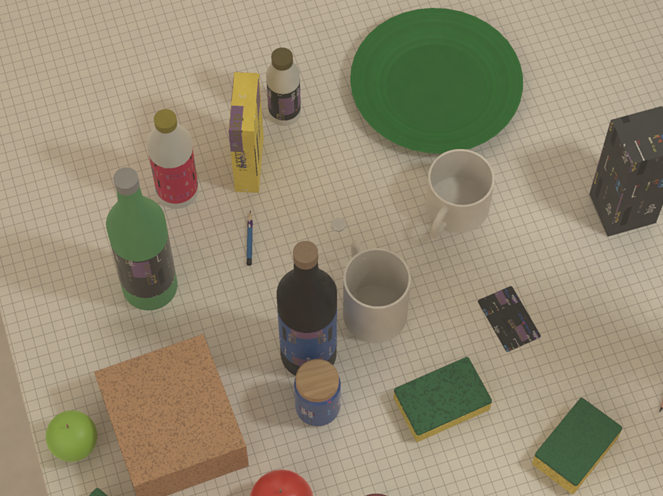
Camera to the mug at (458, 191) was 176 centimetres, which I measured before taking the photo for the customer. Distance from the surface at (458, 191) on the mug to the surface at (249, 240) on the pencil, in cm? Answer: Roughly 23 centimetres
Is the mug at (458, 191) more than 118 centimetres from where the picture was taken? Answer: Yes
